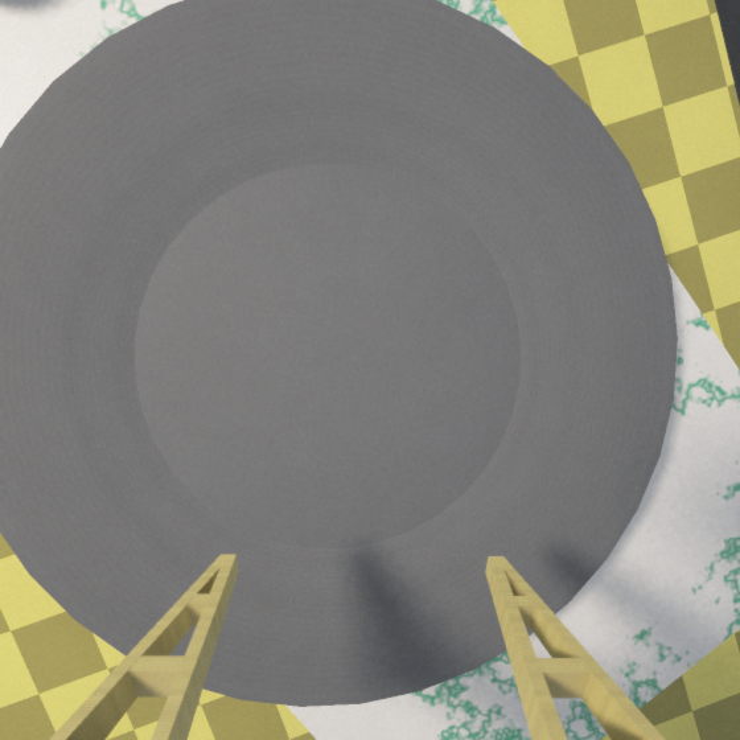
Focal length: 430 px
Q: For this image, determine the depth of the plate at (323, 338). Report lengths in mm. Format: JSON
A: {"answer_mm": 166}
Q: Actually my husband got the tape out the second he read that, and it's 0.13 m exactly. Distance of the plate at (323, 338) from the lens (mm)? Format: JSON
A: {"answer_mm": 130}
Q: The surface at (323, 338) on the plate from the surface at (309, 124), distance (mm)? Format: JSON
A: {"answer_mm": 62}
